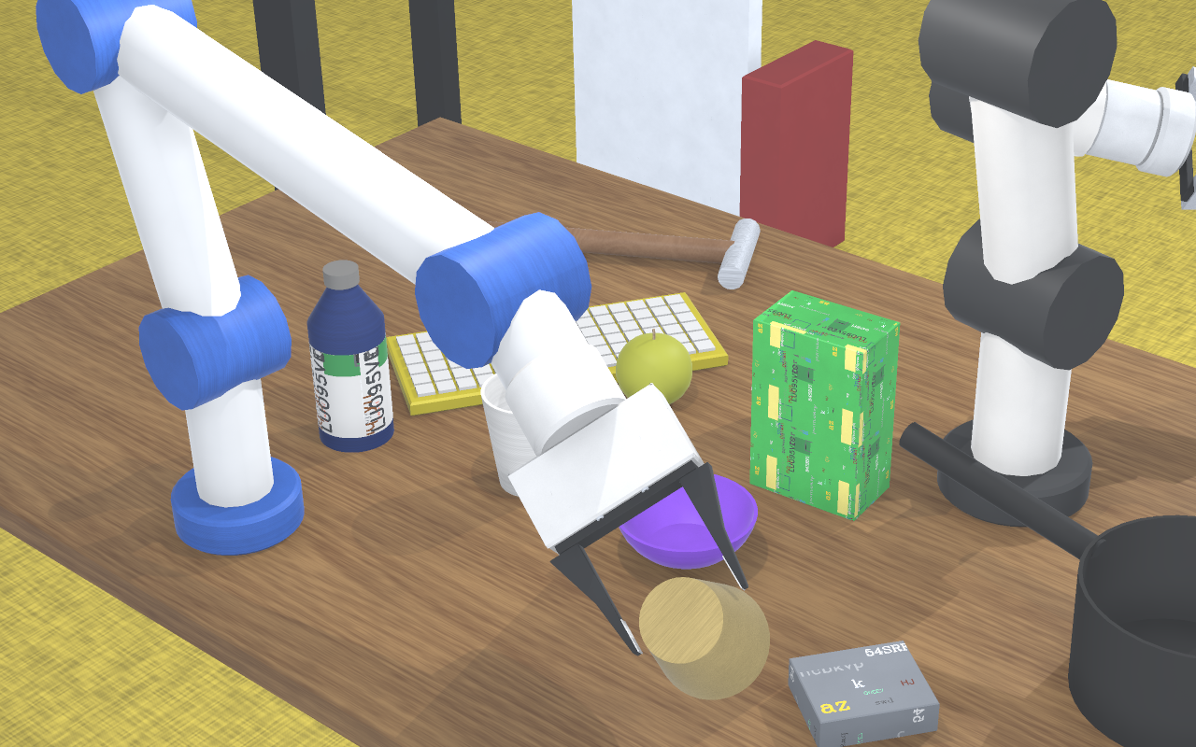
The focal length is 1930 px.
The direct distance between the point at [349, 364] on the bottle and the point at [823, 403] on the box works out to 40.6 cm.
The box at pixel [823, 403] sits 154.7 cm from the camera.
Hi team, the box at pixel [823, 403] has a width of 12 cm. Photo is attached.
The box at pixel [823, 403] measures 12 cm across.
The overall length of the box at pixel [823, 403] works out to 17.9 cm.
